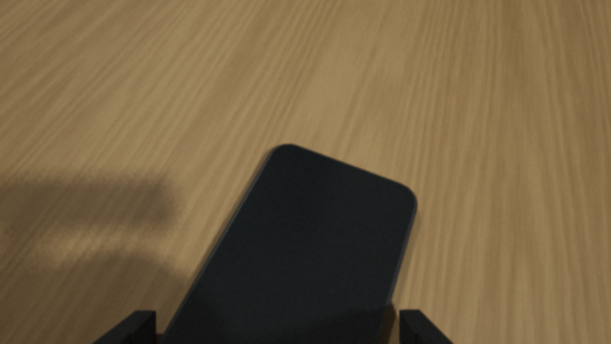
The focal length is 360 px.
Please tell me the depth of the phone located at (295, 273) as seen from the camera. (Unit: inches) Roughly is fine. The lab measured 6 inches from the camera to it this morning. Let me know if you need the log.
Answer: 6 inches
